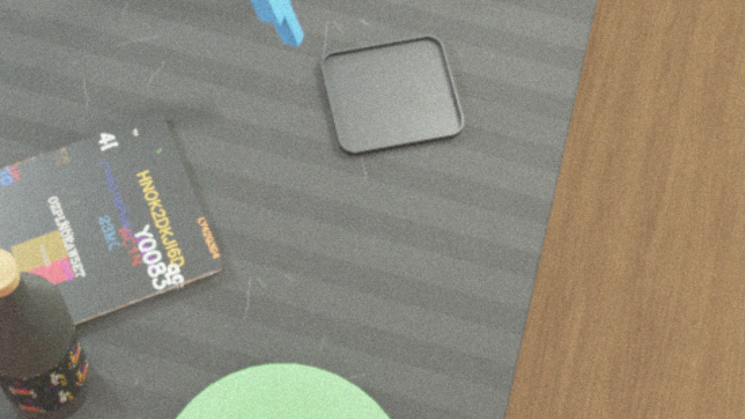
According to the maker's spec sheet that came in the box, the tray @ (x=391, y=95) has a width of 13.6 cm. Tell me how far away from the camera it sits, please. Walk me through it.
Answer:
Physical size = 13.6 cm (as stated)
Opposite edges: (328, 106), (453, 83)
Size in pixels = √((453 − 328)² + (106 − 83)²) = 127 px
Focal length ≈ 1530 px
Distance = focal length × physical size / size in pixels = 1530 × 13.6 / 127 = 163.8 cm
